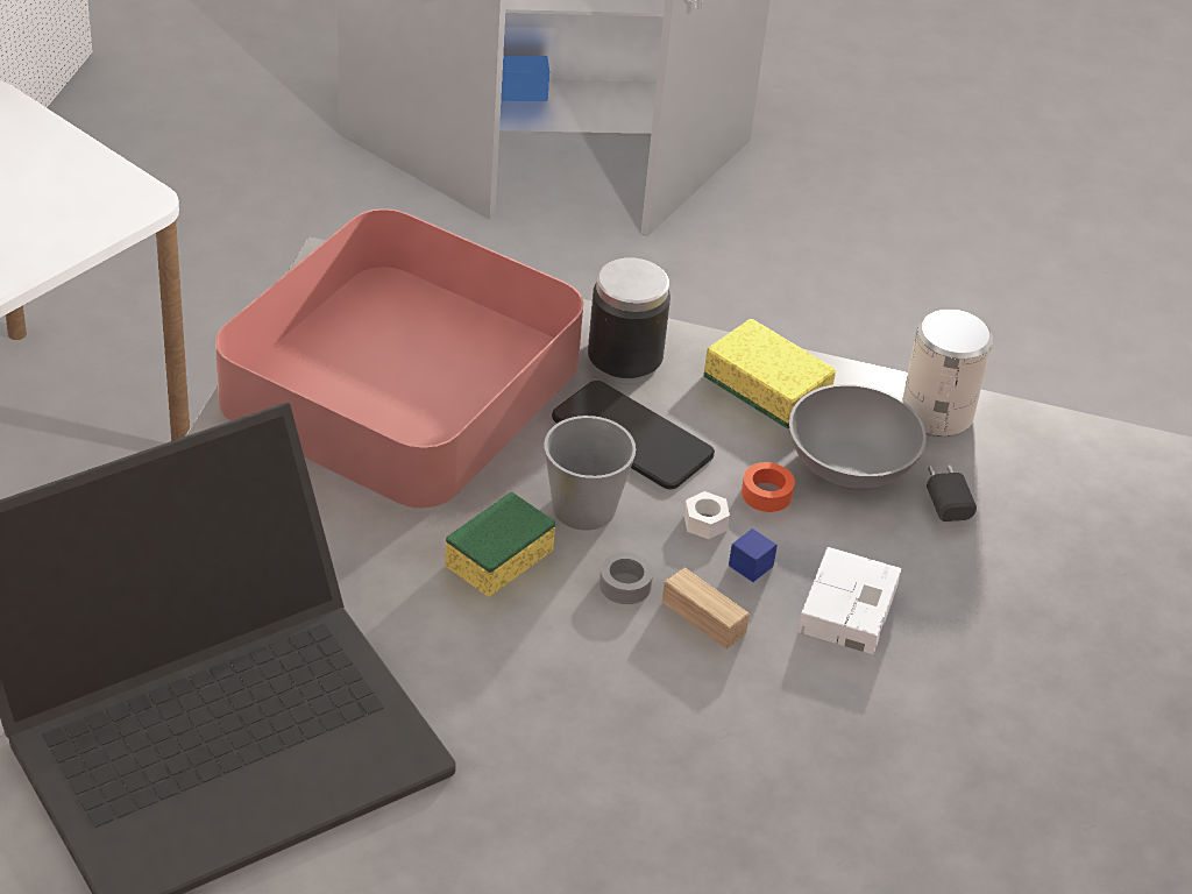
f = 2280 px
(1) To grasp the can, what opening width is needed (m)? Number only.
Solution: 0.07
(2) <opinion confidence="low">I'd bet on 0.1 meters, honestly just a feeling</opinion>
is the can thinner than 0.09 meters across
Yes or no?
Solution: Yes
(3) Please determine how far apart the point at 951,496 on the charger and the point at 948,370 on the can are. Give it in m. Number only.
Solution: 0.13
